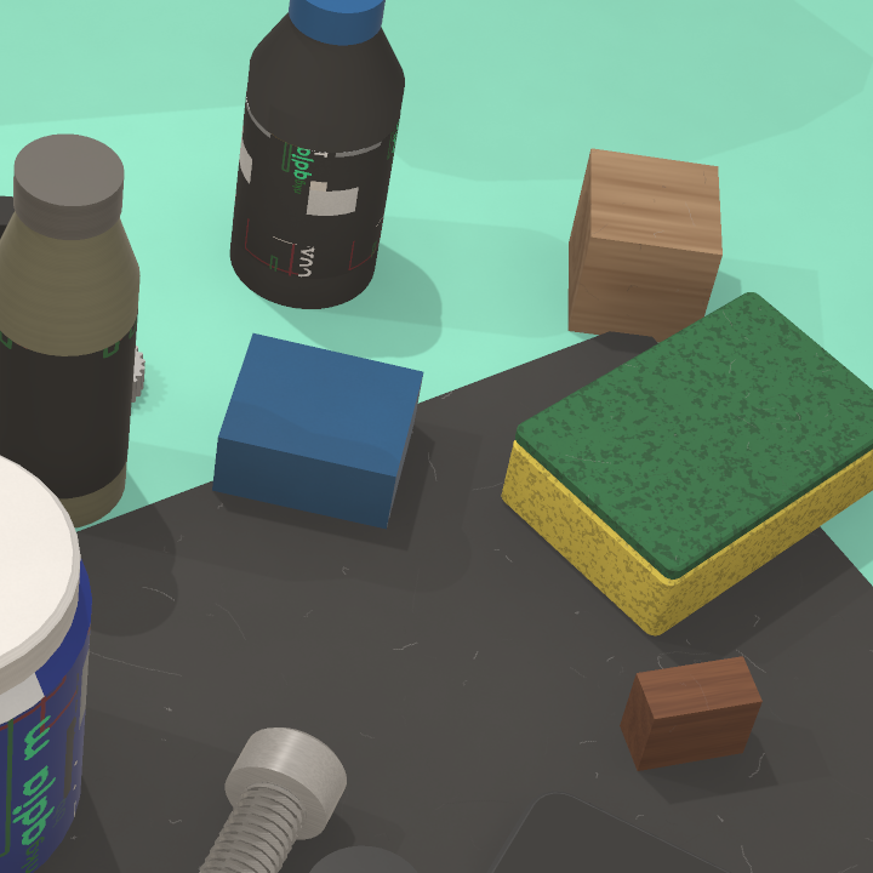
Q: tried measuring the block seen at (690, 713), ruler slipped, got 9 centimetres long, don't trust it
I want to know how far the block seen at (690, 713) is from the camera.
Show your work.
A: Physical size ≈ 4.5 cm
Edge pixels: (619, 725), (760, 700)
Size in pixels = √((760 - 619)² + (725 - 700)²) = 143 px
Focal length ≈ 2550 px
Distance from the camera = focal length · physical size / size in pixels = 2550 · 4.5 / 143 = 80.2 cm
